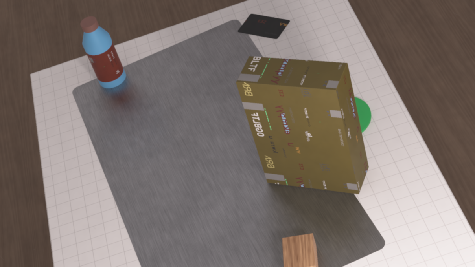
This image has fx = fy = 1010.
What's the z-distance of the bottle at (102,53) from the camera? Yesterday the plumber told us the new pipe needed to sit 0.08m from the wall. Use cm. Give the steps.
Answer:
Real size ≈ 14.4 cm
Edges: (86, 17), (116, 86)
Apparent size = √((116 - 86)² + (86 - 17)²) = 75 px
Distance = focal length × real size / apparent size = 1010 × 14.4 / 75 = 193.9 cm
